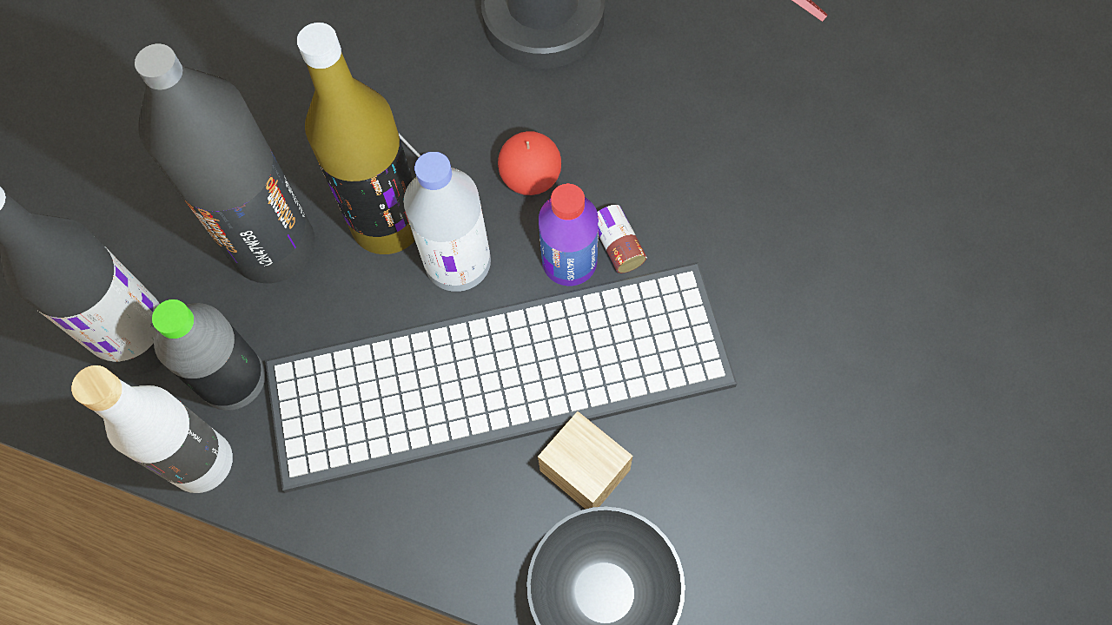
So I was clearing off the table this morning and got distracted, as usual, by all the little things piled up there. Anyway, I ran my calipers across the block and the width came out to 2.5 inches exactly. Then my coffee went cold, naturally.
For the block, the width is 2.5 inches.
